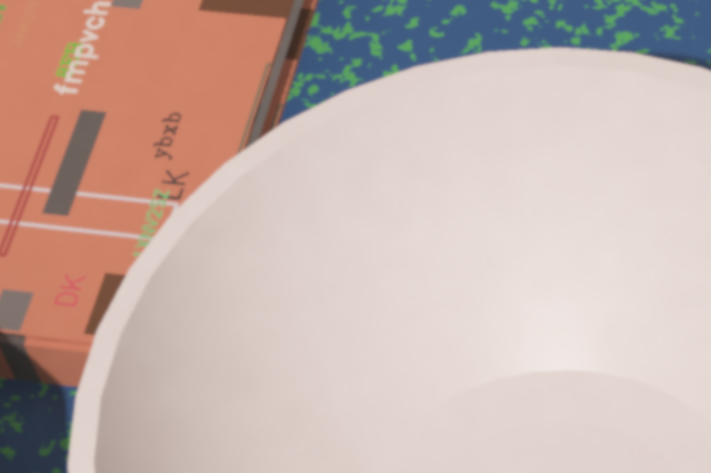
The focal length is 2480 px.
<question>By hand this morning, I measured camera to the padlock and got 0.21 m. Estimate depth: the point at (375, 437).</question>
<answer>The depth at the point at (375, 437) is 0.33 m.</answer>
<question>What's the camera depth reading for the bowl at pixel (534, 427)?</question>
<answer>The bowl at pixel (534, 427) is at a depth of 0.33 m.</answer>
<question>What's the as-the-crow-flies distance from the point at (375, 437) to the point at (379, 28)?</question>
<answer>As the crow flies, the point at (375, 437) to the point at (379, 28) is 0.08 m.</answer>
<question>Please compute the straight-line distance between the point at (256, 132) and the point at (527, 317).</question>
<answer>The distance from the point at (256, 132) to the point at (527, 317) is 0.06 m.</answer>
